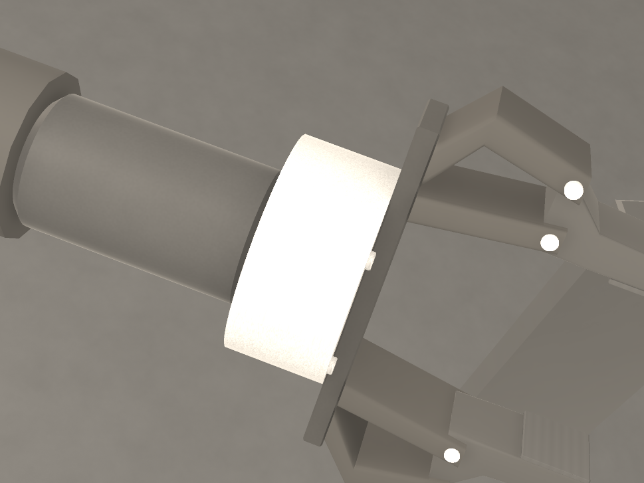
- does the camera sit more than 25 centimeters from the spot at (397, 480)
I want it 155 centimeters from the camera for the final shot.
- Yes
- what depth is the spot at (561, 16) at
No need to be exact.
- 213 centimeters
